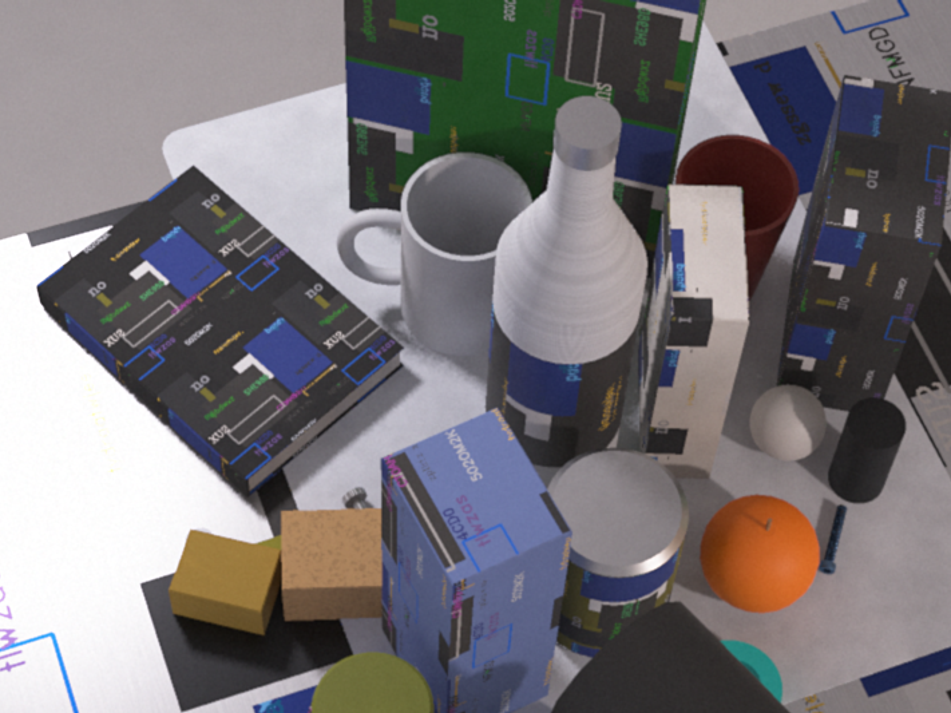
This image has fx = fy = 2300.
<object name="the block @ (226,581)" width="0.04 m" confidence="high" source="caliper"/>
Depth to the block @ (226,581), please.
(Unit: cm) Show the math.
Physical size = 4.0 cm, as given
Edge pixels: (176, 569), (276, 593)
Size in pixels = sqrt((276 - 176)^2 + (593 - 569)^2) = 103 px
Distance = focal length * physical size / size in pixels = 2300 * 4.0 / 103 = 89.3 cm
